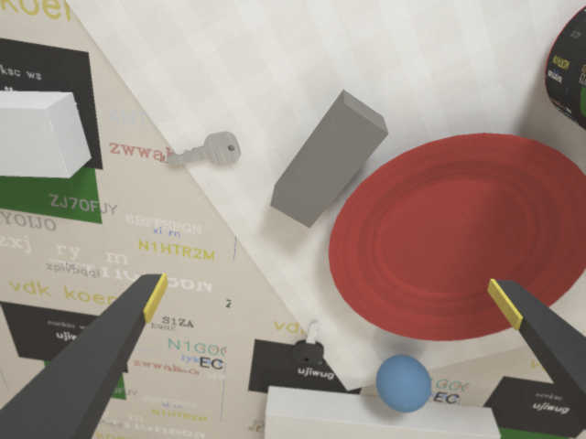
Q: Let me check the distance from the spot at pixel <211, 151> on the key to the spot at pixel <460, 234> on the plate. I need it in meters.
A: About 0.167 m
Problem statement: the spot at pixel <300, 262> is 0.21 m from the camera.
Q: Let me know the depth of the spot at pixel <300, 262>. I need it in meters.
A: 0.21 m
